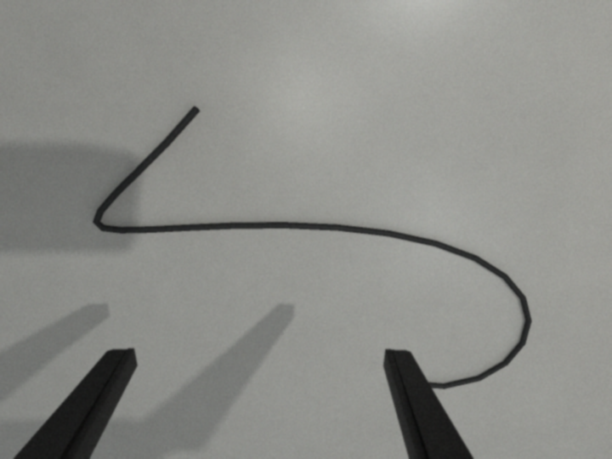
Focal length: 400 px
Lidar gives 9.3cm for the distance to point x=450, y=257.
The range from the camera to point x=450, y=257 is 9.3cm.
